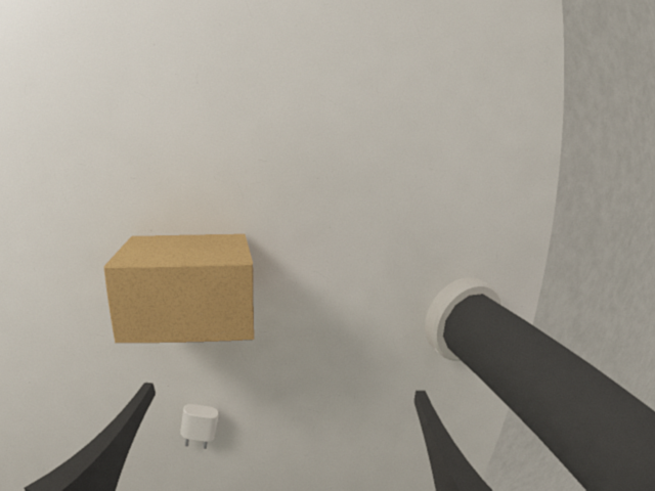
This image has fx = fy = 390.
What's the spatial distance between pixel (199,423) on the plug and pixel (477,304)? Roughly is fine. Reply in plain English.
Straight-line distance, pixel (199,423) on the plug to pixel (477,304): 29 centimeters.
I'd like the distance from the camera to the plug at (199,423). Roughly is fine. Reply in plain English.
The range from the camera to the plug at (199,423) is 33 centimeters.
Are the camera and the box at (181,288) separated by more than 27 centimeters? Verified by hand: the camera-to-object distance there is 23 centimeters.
Nope.
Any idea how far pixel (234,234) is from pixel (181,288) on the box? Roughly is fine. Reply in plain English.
Measured in 3D, the distance from pixel (181,288) on the box to pixel (234,234) is 9 centimeters.
